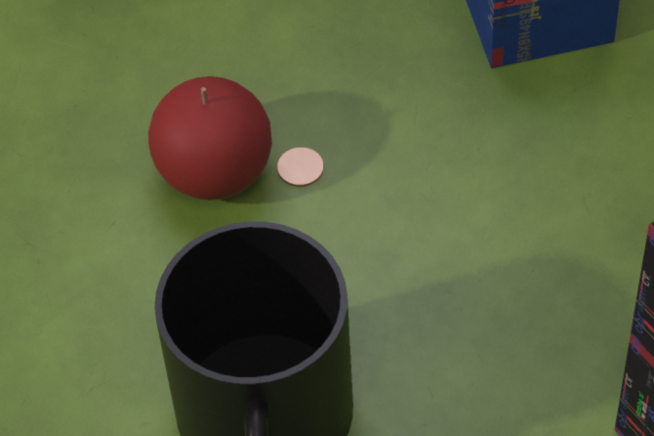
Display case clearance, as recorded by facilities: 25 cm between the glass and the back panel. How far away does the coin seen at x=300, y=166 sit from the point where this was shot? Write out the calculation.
Real span ≈ 2.3 cm
Endpoints: (277, 167), (323, 167)
Span in the image = 323 - 277 = 46 px
Focal length ≈ 2060 px
Depth = focal length × real span / span in the image = 2060 × 2.3 / 46 = 103.0 cm
